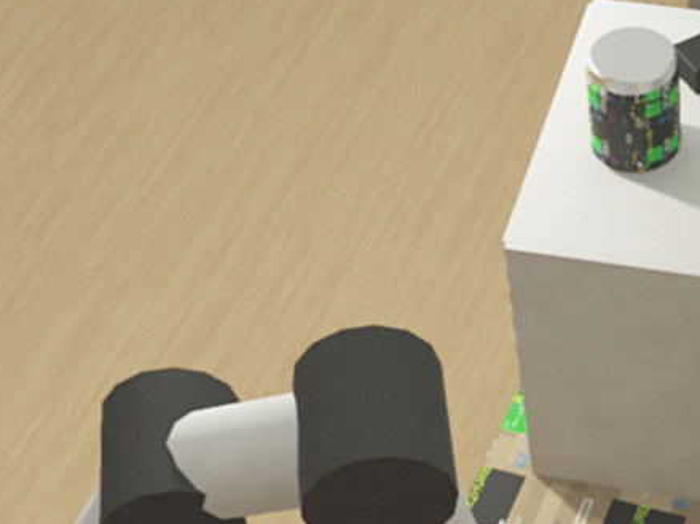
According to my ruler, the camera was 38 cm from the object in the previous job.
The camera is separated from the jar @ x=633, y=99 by 166 cm.
